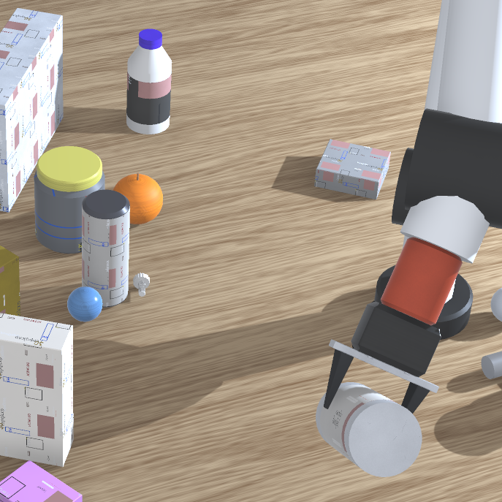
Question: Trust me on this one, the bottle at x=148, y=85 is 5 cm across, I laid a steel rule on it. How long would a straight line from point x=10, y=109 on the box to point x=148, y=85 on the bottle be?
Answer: 22 cm.

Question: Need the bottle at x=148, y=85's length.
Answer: 13 cm.

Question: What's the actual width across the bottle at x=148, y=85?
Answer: 5 cm.

